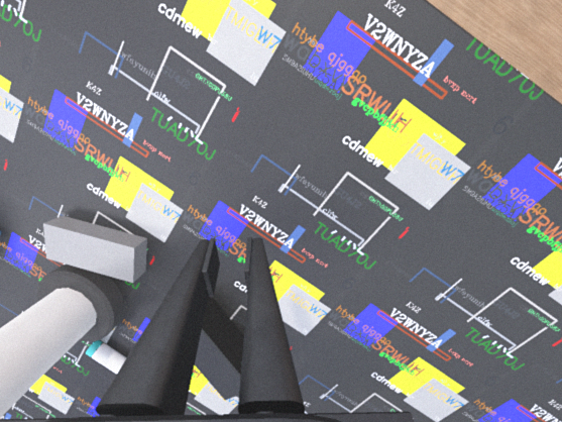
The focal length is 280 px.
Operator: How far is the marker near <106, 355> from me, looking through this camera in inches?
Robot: 12.5
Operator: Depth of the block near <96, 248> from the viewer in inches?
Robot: 10.2
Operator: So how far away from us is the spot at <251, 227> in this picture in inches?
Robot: 9.9
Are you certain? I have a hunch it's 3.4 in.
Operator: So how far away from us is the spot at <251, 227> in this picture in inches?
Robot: 9.9
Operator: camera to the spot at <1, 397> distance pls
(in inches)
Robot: 7.9
